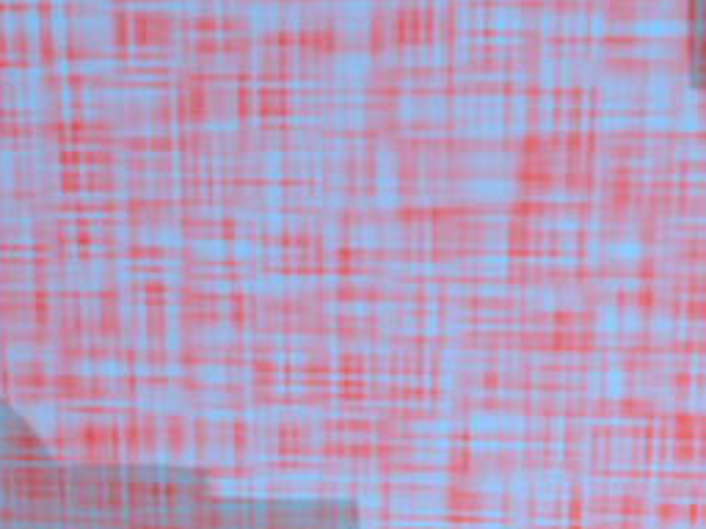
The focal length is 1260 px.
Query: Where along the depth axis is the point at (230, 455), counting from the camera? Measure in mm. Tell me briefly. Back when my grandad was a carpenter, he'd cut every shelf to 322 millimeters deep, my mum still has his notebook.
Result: Approximately 220 millimeters.
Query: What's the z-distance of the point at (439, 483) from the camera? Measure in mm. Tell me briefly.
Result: Its depth is about 217 millimeters.
